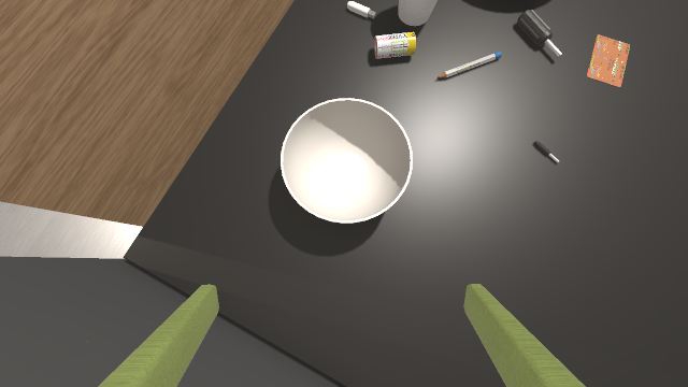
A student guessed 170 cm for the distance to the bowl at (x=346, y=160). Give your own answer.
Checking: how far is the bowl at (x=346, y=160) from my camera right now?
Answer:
43.9 cm
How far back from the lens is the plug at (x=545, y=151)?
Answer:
43.6 cm
